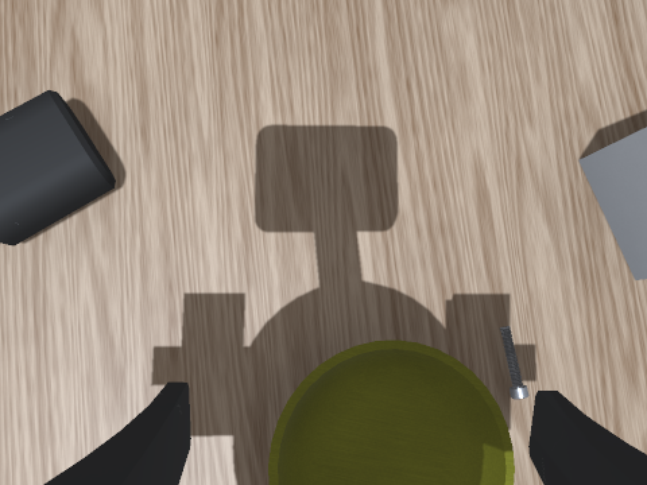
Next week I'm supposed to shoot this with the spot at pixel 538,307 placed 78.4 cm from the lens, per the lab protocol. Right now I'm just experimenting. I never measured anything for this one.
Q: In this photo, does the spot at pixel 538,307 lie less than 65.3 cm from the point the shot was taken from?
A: yes
